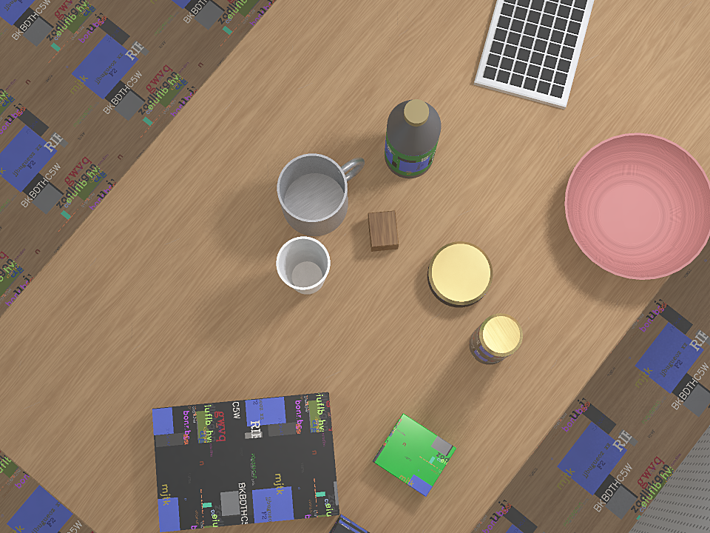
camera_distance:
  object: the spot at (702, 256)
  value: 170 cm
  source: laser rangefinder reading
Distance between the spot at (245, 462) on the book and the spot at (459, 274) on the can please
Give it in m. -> 0.28
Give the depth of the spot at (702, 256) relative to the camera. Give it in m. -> 1.7
